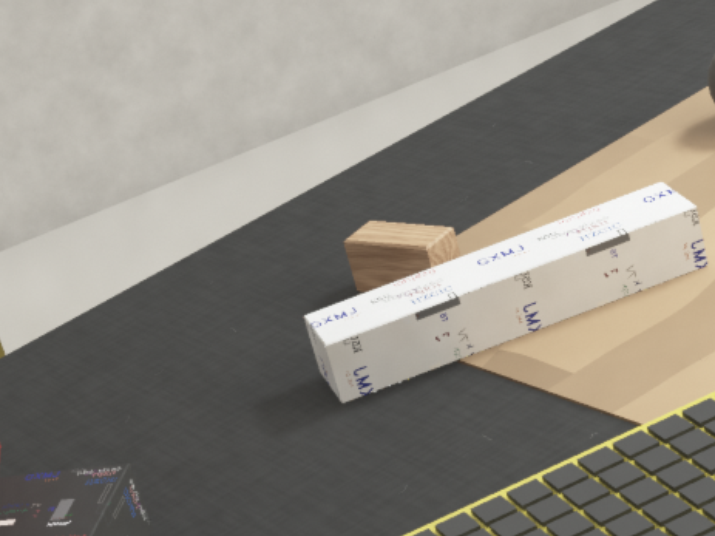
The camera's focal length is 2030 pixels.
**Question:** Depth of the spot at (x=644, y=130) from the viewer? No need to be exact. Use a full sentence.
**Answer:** In camera coordinates, the spot at (x=644, y=130) has a depth of 1.33 metres.

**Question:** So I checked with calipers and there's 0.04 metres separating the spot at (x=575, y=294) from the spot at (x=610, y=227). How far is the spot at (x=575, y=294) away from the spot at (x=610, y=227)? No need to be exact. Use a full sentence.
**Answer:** In the real scene, the spot at (x=575, y=294) and the spot at (x=610, y=227) are separated by 0.04 metres, point to point.

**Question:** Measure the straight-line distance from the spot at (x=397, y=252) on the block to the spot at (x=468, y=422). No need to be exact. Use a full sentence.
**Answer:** Between the spot at (x=397, y=252) on the block and the spot at (x=468, y=422), the distance is 0.16 metres.

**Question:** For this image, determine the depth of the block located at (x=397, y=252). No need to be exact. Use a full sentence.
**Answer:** In camera coordinates, the block located at (x=397, y=252) has a depth of 1.15 metres.

